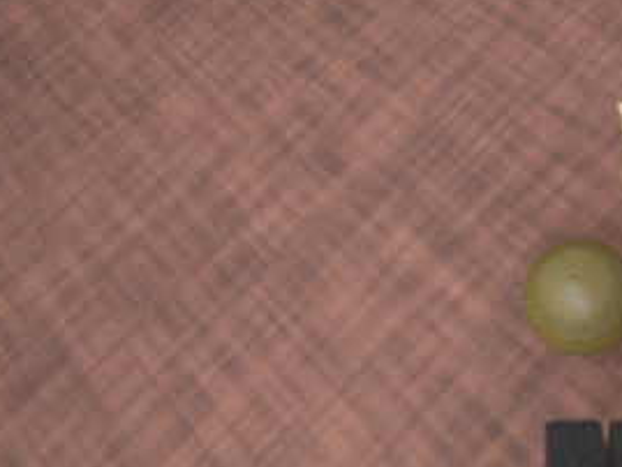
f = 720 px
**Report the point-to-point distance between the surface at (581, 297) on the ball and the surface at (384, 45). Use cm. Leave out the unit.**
16.8

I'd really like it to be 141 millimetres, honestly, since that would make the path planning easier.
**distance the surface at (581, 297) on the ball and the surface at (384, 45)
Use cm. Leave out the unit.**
16.8

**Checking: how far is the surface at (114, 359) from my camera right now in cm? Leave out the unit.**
33.5

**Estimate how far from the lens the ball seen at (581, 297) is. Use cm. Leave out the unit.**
21.5

